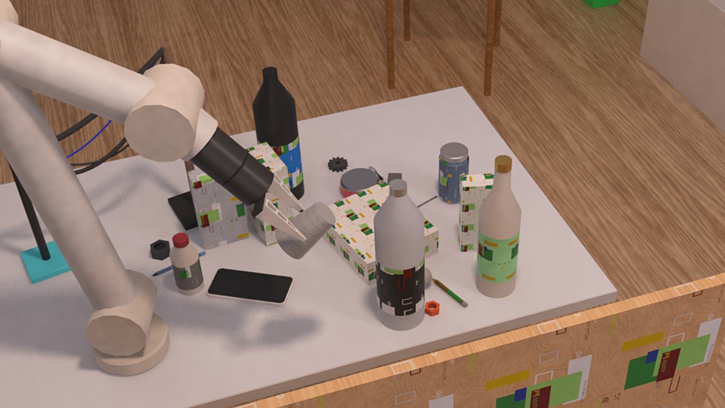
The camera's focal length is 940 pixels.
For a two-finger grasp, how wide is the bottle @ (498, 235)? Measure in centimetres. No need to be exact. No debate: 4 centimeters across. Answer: 4 centimeters
